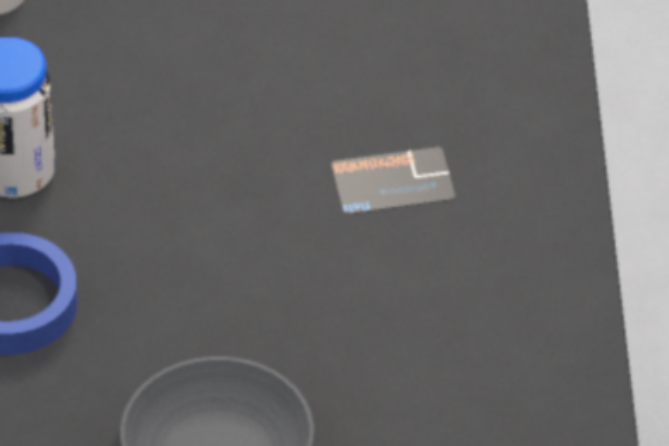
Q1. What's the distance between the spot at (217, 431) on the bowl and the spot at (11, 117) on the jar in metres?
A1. 0.29 m

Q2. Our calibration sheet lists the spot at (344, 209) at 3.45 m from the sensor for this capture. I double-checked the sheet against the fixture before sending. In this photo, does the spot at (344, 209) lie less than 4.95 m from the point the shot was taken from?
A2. yep

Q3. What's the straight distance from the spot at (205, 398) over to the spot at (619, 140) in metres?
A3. 1.39 m

